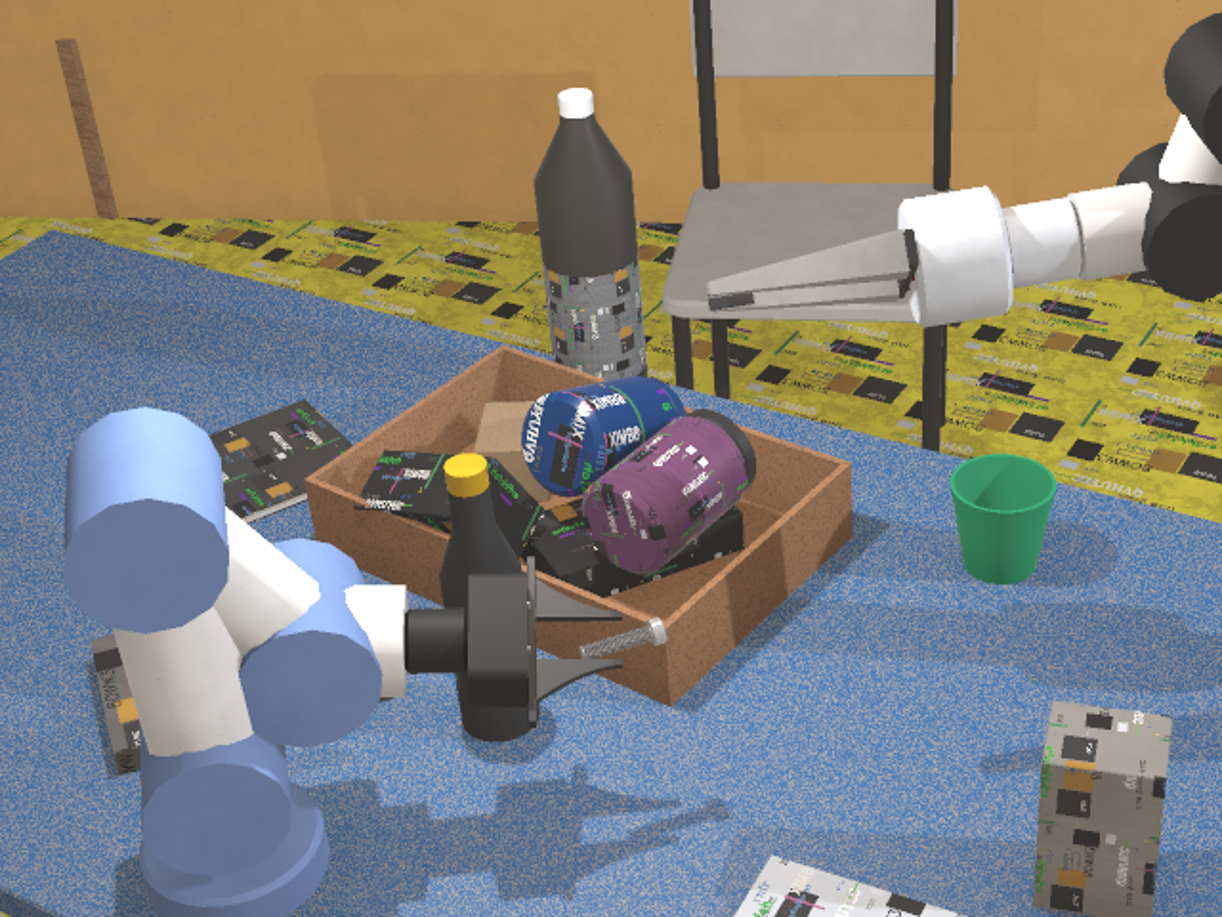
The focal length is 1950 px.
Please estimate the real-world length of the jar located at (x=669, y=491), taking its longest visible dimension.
0.5 ft.
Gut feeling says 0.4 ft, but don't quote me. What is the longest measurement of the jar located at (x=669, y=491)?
0.5 ft.
